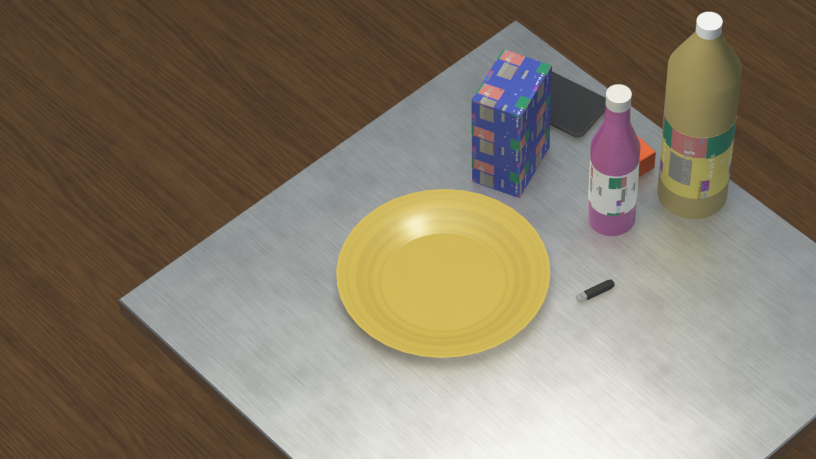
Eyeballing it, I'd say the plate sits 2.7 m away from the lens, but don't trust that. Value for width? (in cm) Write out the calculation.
Depth ≈ 298.7 cm
Endpoints: (336, 273), (549, 273)
Size in the image = 549 - 336 = 213 px
Focal length ≈ 2450 px
Real size = depth · size in the image / focal length = 298.7 · 213 / 2450 = 26.0 cm
